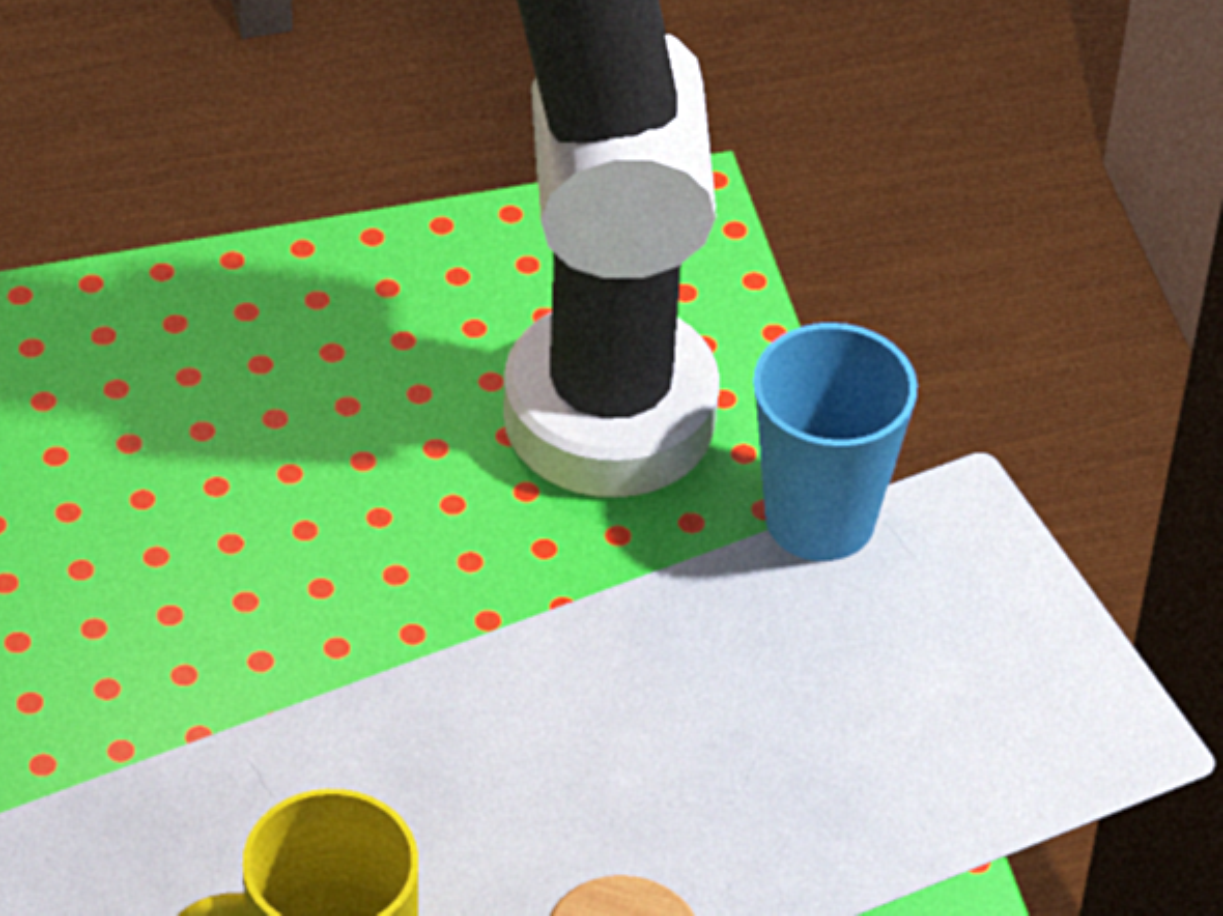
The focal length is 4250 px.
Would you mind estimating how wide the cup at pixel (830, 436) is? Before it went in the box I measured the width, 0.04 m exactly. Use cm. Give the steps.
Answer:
Real span = 4.0 cm (from the question)
No estimate is needed, so the answer is 4.0 cm.
